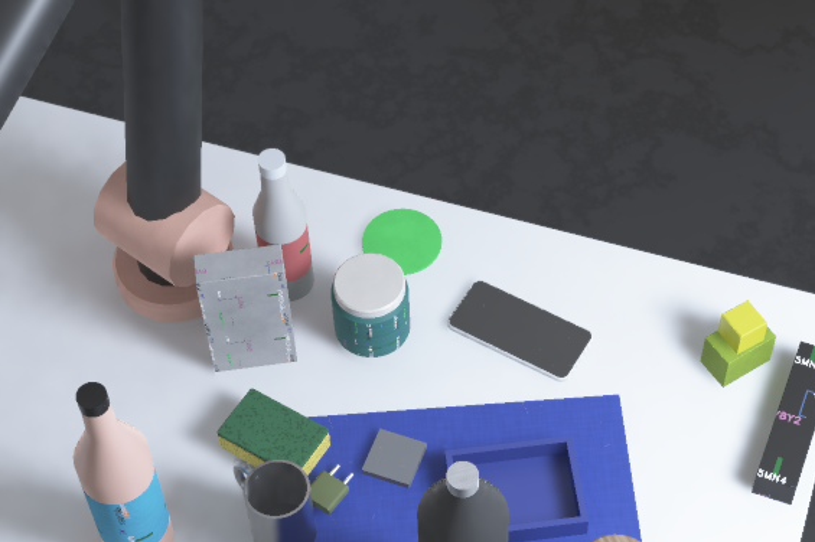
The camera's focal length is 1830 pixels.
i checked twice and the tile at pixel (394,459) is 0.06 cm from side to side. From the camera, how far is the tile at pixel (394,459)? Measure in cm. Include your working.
0.06 cm can't be right, so I'll go by the picture.
Actual span ≈ 5.5 cm
Opposite edges: (371, 451), (417, 466)
Span in pixels = sqrt((417 - 371)^2 + (466 - 451)^2) = 48 px
Distance from the camera = focal length * actual span / span in pixels = 1830 * 5.5 / 48 = 209.7 cm
